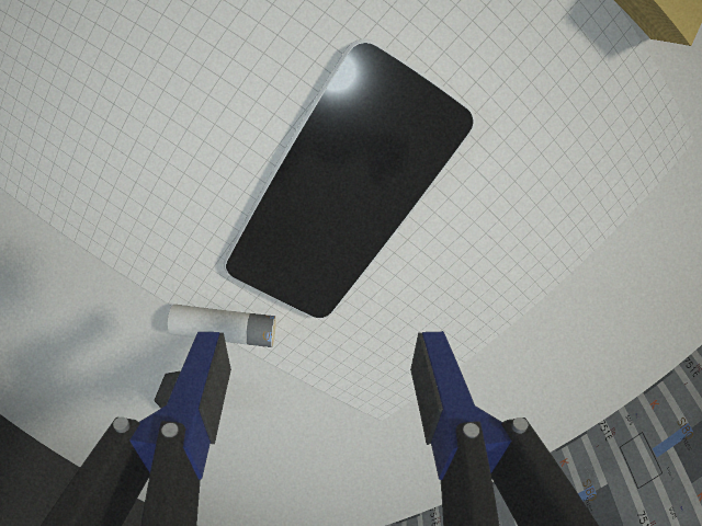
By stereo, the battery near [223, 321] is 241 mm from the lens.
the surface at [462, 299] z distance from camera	257 mm.
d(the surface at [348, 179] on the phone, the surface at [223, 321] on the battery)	119 mm.
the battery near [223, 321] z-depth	241 mm.
